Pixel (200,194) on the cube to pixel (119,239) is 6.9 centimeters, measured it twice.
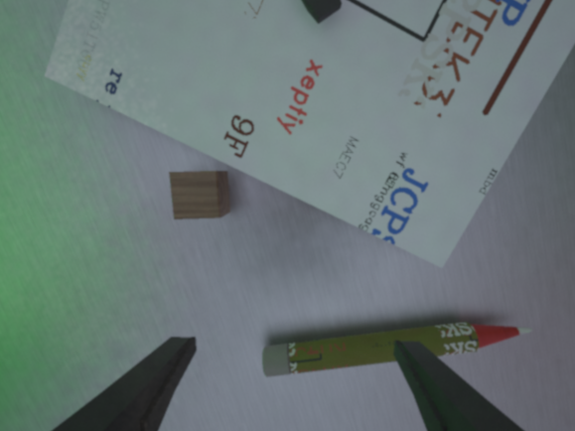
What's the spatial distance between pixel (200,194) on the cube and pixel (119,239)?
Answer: 6.9 centimeters
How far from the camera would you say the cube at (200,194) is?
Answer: 14.3 centimeters
